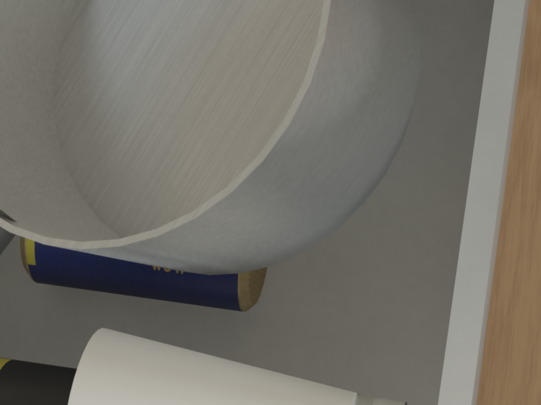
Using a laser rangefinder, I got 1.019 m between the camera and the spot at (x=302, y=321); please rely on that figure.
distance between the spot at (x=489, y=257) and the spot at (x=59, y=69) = 0.311 m
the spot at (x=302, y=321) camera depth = 1.019 m
